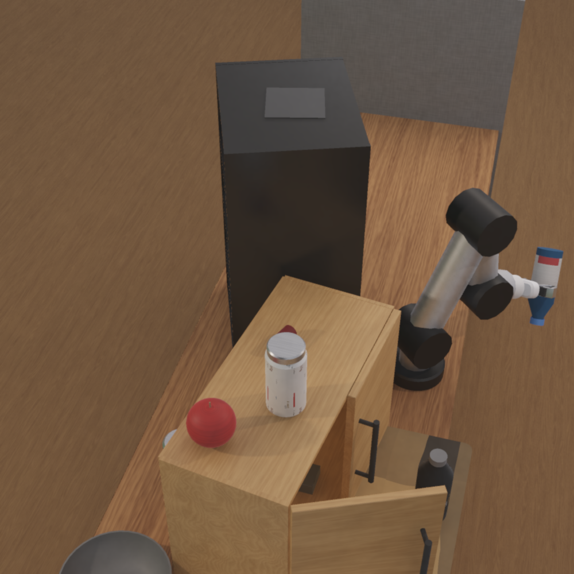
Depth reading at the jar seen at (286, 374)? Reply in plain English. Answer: The jar seen at (286, 374) is at a depth of 1.39 m.
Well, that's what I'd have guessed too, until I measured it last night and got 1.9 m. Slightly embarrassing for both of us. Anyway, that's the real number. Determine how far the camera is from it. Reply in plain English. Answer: The jar seen at (286, 374) is at a depth of 1.9 m.
